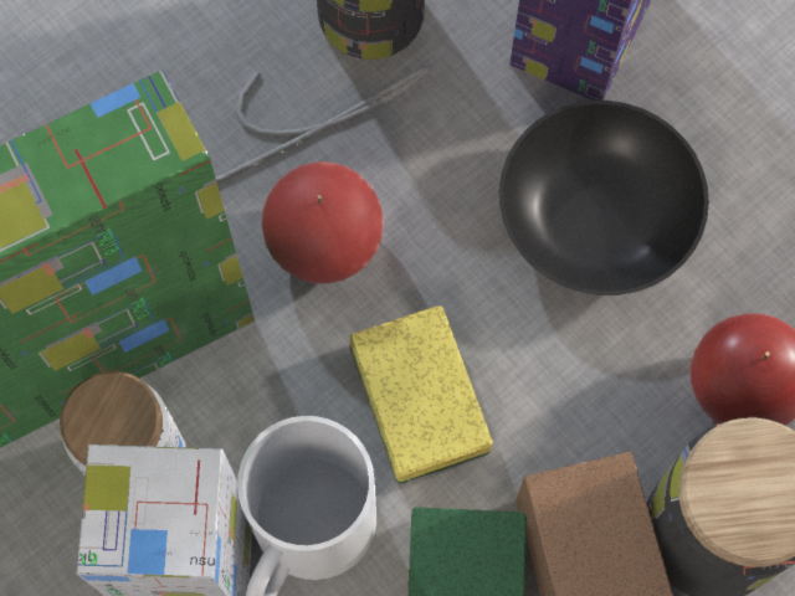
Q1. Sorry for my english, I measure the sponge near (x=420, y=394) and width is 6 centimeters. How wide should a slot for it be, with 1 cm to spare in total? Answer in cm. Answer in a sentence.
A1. Going by the figure you gave, it's 7 cm.

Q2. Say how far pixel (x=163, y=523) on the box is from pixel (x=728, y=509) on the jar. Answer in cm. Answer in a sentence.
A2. It comes to 29 cm.

